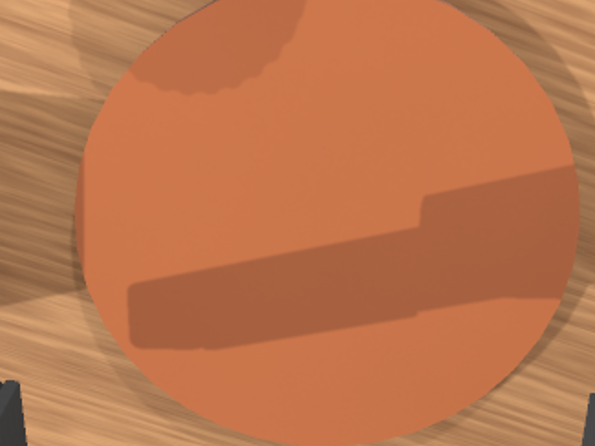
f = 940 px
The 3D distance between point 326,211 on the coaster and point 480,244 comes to 1.1 inches.
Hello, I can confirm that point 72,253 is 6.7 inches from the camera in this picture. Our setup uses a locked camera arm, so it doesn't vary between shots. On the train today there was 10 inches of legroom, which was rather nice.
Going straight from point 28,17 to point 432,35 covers 2.6 inches.
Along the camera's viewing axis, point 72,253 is 6.7 inches out.
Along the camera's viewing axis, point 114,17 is 6.1 inches out.
